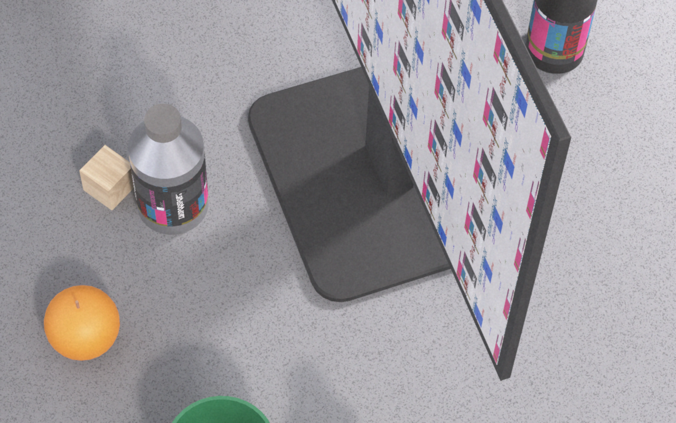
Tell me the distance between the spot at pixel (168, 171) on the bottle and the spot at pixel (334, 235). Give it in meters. 0.17 metres
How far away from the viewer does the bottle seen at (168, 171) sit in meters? 1.46 metres
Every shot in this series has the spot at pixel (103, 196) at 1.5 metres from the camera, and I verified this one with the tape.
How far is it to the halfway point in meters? 0.75 metres
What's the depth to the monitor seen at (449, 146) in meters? 1.23 metres
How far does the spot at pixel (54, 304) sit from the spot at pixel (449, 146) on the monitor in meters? 0.38 metres
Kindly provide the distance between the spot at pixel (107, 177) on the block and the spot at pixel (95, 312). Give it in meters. 0.14 metres
